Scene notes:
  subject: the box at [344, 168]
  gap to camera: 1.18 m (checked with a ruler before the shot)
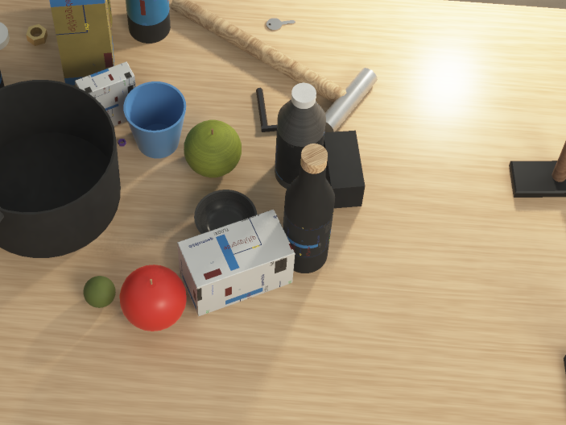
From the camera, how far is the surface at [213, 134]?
approx. 1.18 m
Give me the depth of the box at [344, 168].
1.18 m
